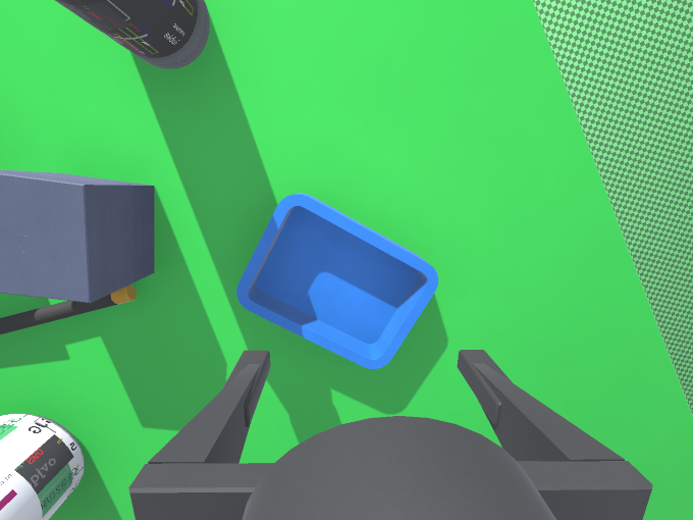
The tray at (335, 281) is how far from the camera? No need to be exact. Roughly 0.19 metres from the viewpoint.
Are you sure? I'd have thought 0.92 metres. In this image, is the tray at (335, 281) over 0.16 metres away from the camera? Yes.
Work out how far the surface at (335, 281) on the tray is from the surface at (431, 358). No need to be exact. 0.09 metres or so.
